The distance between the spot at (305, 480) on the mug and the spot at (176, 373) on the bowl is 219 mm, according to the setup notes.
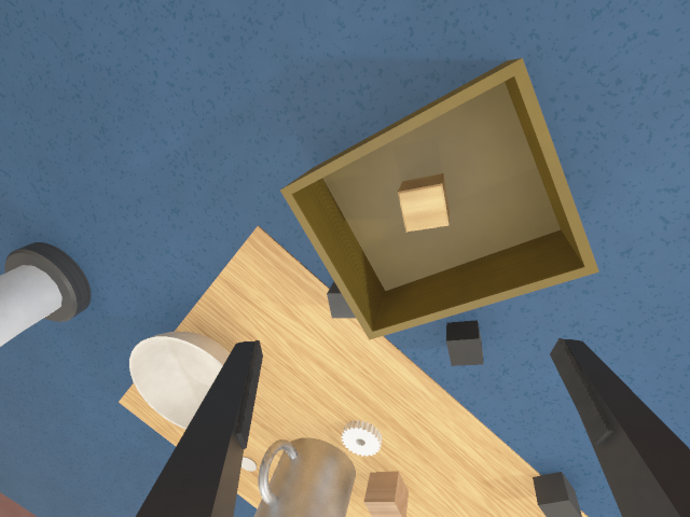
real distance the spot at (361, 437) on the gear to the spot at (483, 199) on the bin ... 328 mm
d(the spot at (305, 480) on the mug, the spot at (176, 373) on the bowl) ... 219 mm
